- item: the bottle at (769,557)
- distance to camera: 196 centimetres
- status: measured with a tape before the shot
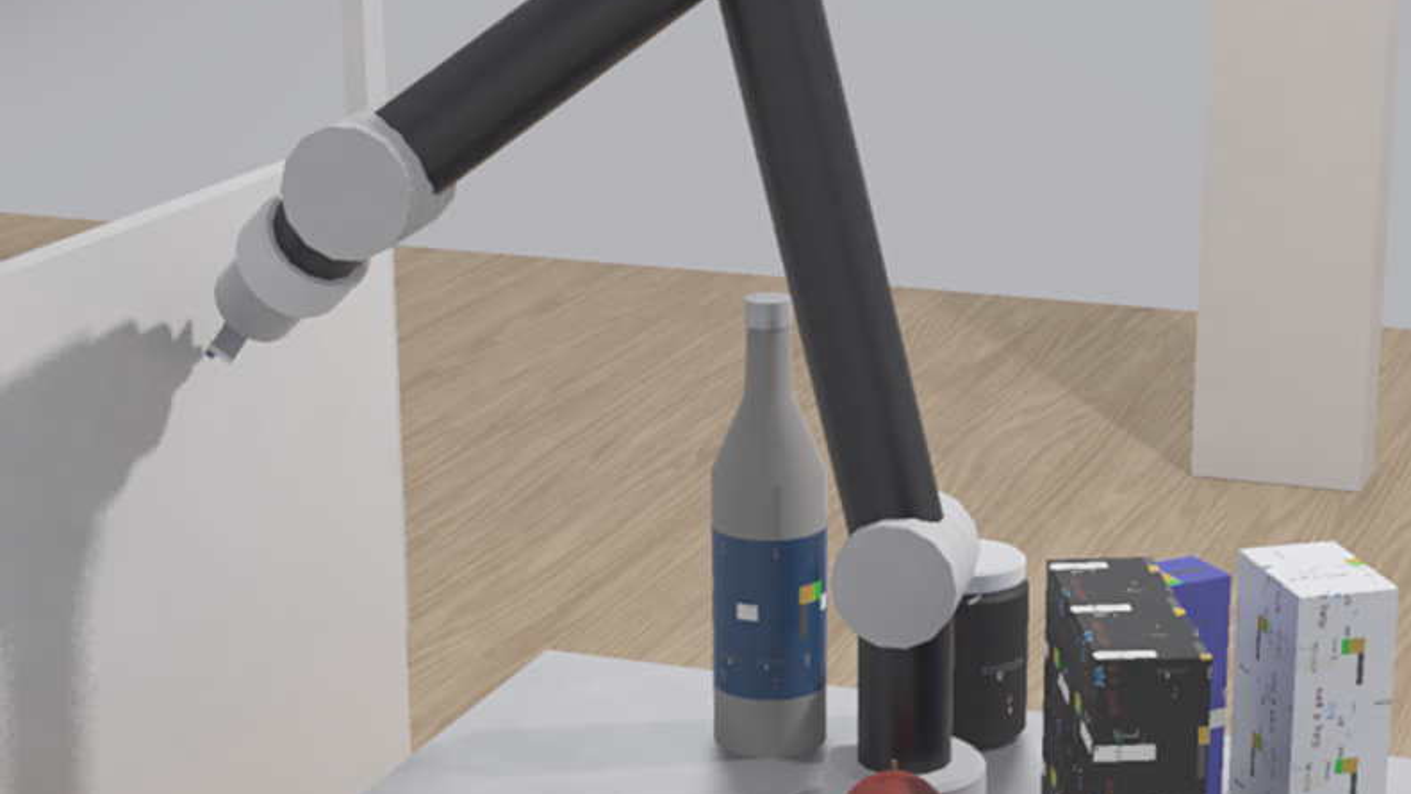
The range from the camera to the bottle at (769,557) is 196 centimetres.
